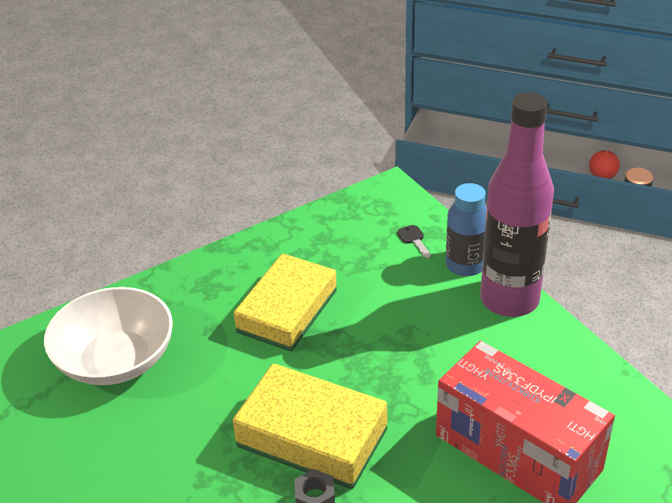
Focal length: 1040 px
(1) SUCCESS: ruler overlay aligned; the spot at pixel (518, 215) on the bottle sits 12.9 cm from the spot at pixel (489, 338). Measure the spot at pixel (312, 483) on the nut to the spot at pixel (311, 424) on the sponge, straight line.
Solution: It comes to 4.7 cm.
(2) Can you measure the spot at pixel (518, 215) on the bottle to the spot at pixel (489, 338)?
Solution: From what you told me, 12.9 cm.
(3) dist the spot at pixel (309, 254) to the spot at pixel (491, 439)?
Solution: I get 31.6 cm.
